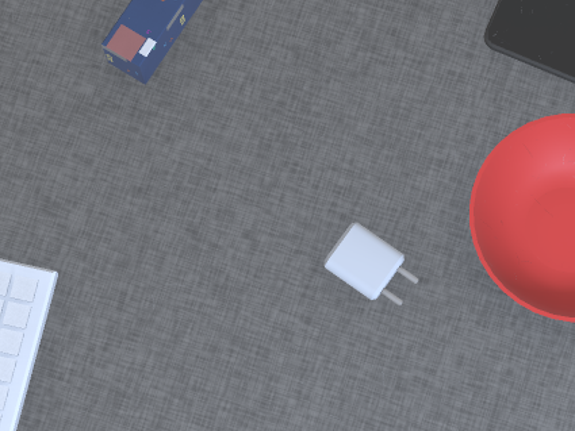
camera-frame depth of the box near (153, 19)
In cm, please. 114cm.
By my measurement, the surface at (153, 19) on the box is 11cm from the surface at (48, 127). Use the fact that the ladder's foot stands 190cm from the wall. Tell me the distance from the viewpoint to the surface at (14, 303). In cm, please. 111cm.
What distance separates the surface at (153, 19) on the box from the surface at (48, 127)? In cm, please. 11cm.
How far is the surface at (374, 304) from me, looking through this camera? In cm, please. 112cm.
